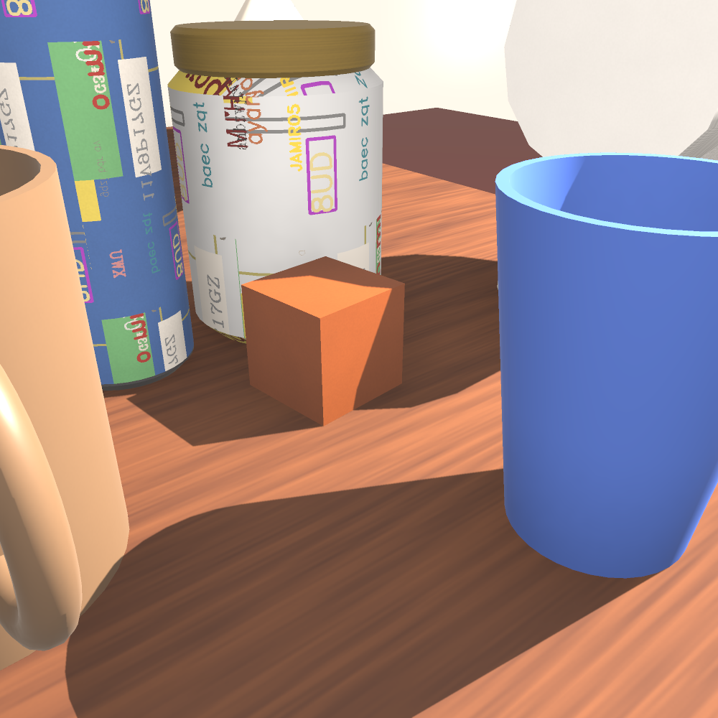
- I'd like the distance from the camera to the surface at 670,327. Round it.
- 13 centimetres
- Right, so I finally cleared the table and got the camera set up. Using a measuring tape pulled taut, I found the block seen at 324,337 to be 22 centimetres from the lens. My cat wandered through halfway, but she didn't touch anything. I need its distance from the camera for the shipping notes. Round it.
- 22 centimetres
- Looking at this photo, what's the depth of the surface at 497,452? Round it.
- 22 centimetres
